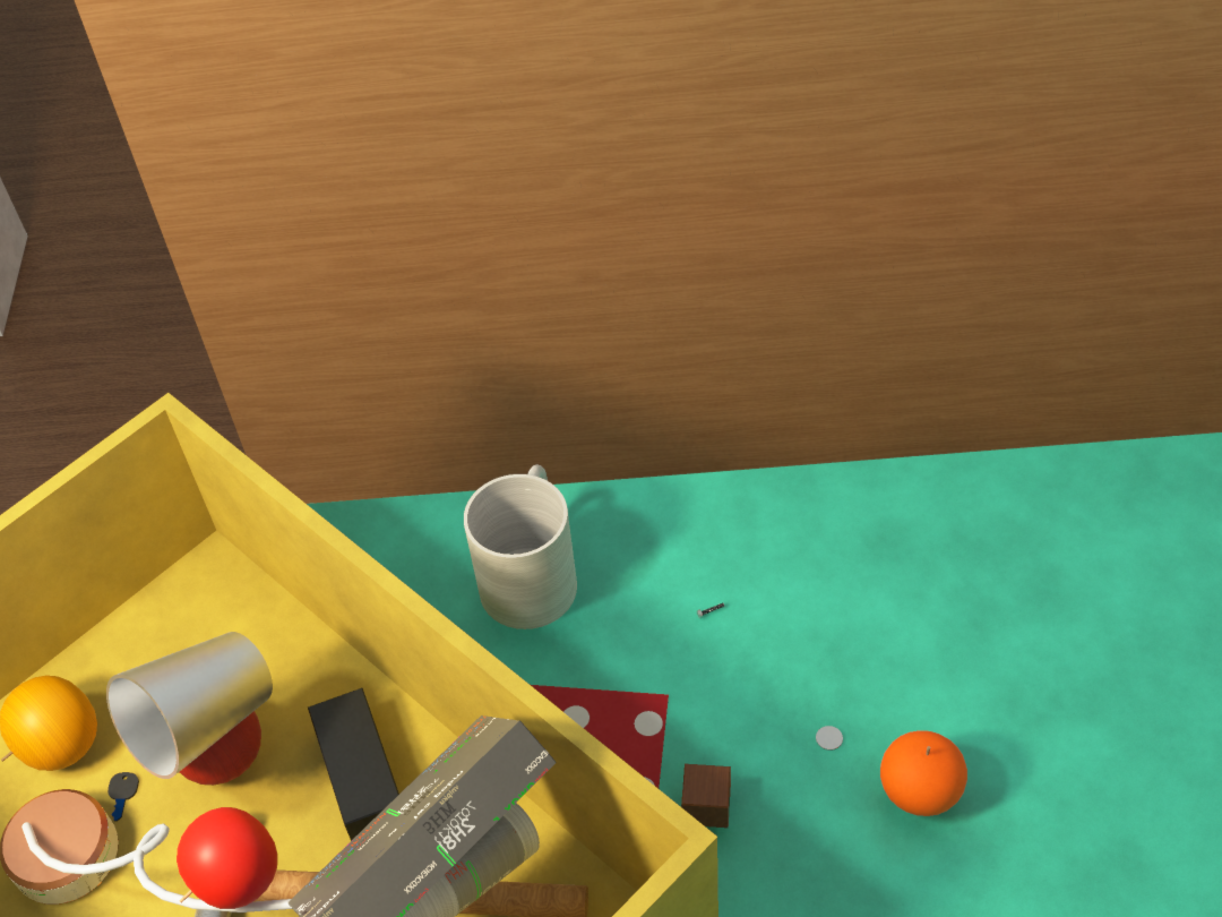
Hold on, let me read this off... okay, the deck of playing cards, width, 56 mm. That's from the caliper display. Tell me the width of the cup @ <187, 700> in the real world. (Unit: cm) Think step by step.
Distance from the camera ≈ 117.2 cm
Edges: (174, 652), (210, 746)
Apparent size = √((210 − 174)² + (746 − 652)²) = 101 px
Focal length ≈ 1600 px
Physical size = distance from the camera × apparent size / focal length = 117.2 × 101 / 1600 = 7.4 cm
